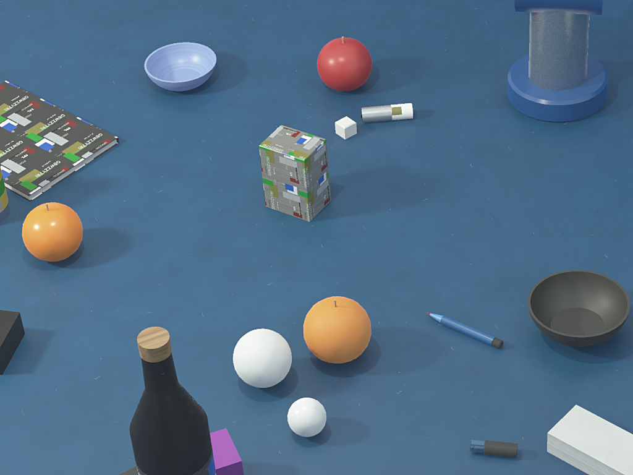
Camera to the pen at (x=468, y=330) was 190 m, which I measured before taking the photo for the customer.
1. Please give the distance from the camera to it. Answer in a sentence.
About 192 centimetres, going by the photo. Is 190 m a typo?
